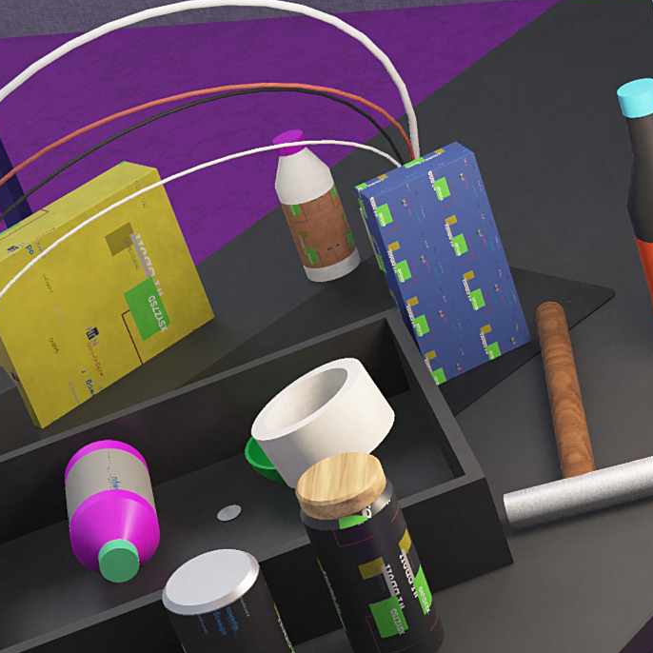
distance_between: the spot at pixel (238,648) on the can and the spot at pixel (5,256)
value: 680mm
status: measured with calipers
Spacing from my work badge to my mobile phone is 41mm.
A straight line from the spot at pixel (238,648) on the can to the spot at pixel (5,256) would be 680mm long.
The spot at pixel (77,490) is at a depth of 1640mm.
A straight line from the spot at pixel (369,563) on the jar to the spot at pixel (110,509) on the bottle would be 329mm long.
